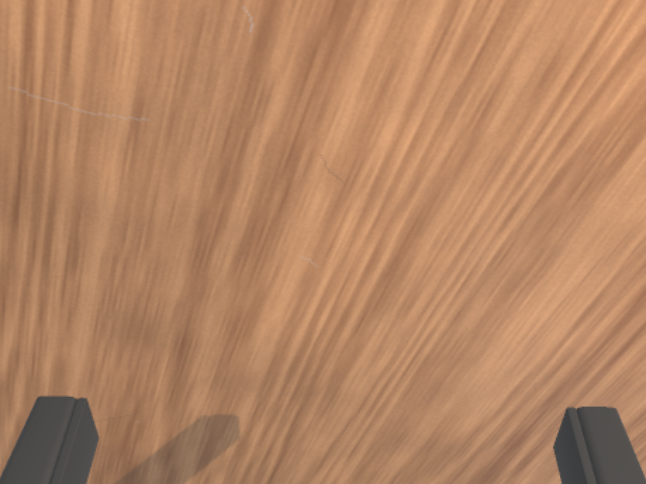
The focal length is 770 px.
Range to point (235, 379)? approximately 24.3 cm
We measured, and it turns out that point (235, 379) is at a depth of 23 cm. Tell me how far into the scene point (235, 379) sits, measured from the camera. 23 cm
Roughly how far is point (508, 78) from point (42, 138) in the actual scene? approximately 10 cm
